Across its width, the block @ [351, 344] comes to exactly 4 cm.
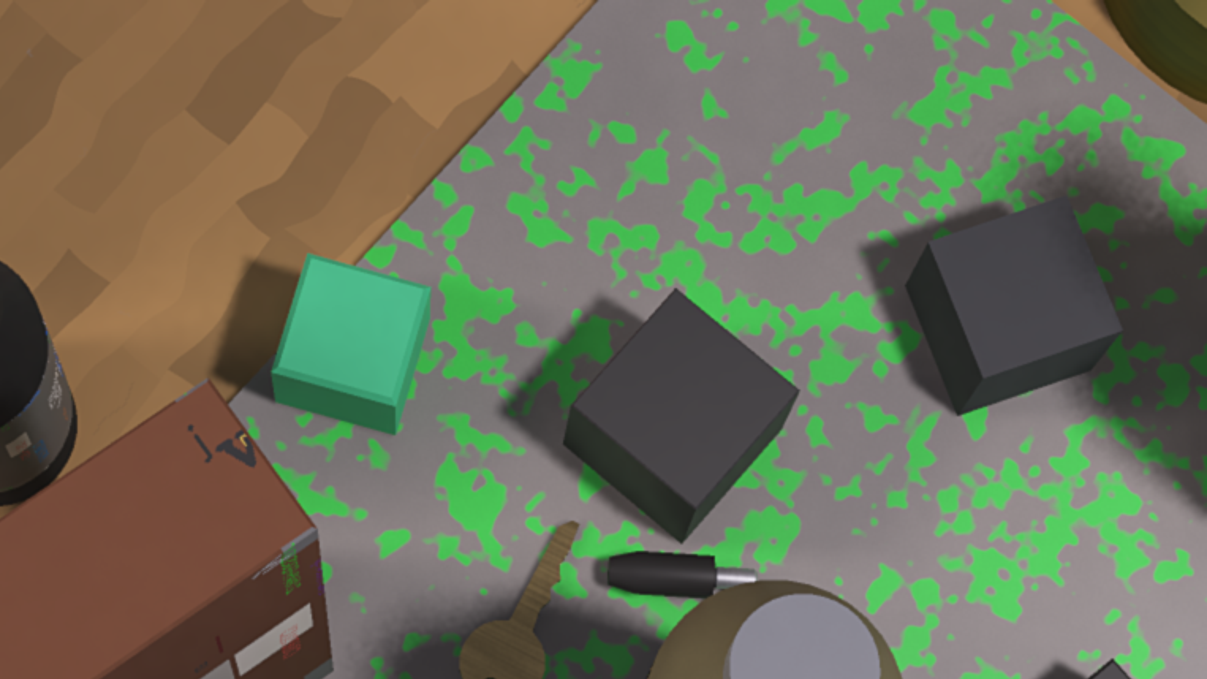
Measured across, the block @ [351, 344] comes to 4 cm.
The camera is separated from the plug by 94 cm.
